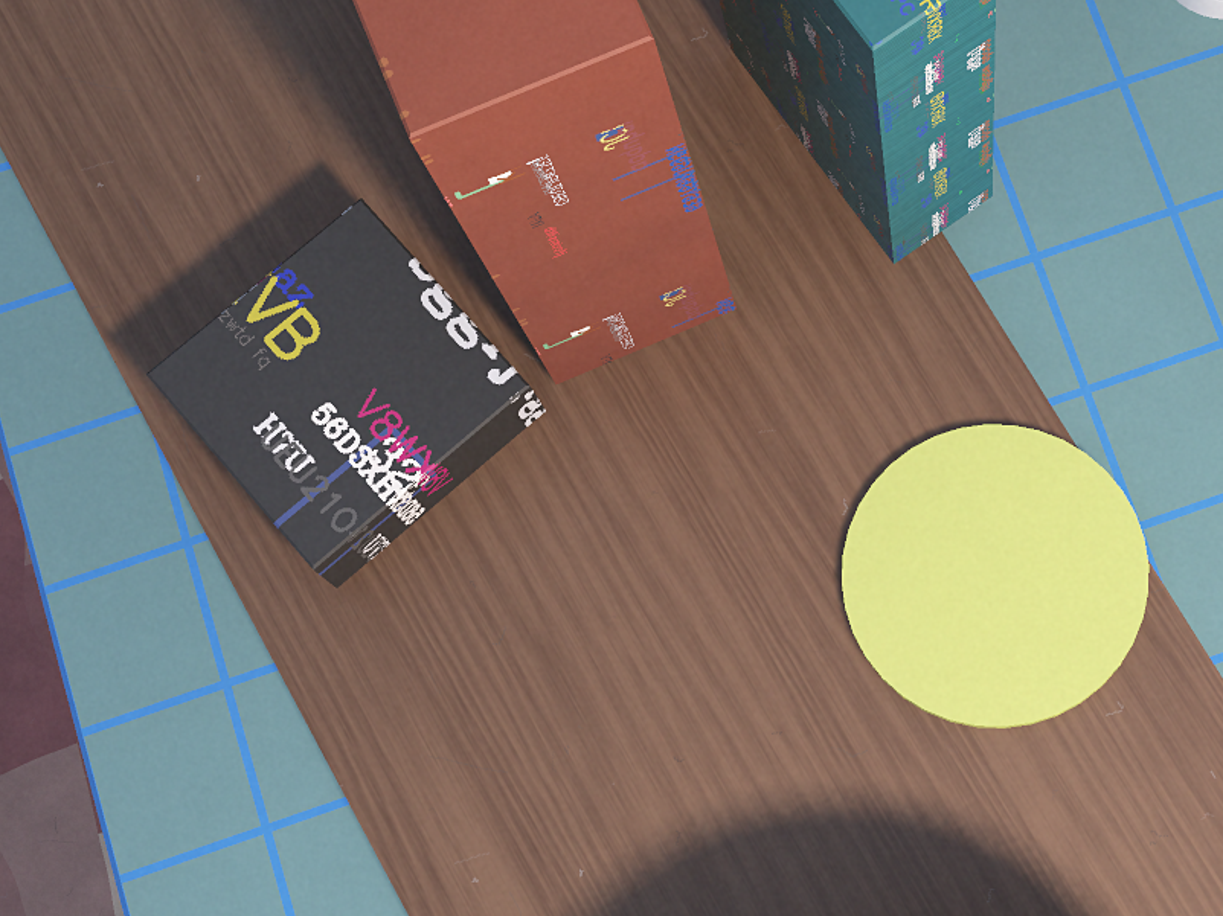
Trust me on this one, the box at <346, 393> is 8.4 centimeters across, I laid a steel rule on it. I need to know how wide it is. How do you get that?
True size = 8.4 cm (from the question)
So the width is 8.4 cm.
